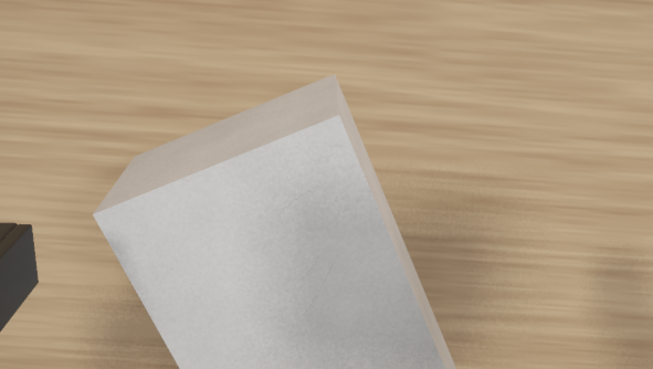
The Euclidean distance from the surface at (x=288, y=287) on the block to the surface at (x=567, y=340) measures 9 centimetres.
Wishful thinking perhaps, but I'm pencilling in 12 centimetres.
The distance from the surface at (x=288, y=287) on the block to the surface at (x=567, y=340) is 9 centimetres.
